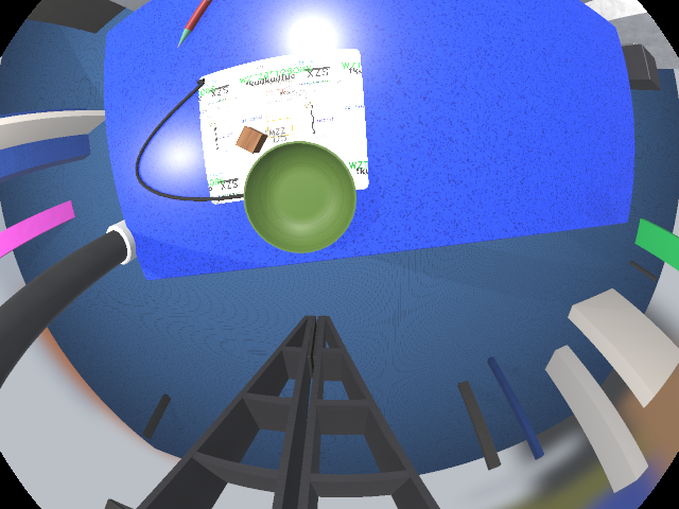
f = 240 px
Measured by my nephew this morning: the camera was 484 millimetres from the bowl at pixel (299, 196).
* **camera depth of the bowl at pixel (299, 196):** 484 millimetres
